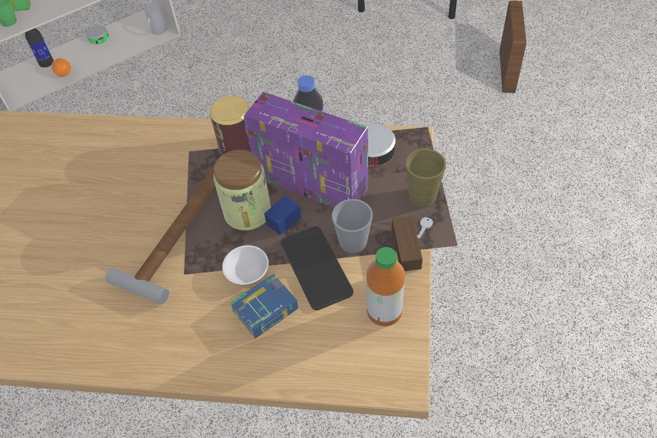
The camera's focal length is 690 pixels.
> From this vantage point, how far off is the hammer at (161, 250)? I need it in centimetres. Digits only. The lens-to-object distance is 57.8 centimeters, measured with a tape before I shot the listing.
57.8
